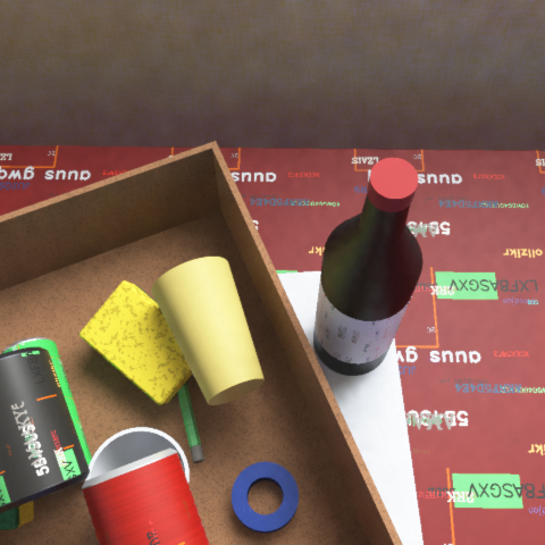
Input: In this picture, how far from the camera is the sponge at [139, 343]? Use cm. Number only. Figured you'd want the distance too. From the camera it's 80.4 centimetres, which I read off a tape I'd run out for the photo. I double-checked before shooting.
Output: 80.4
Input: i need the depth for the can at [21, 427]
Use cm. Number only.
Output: 64.9
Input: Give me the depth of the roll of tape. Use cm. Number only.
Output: 78.3
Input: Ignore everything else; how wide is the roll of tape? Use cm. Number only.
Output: 6.9
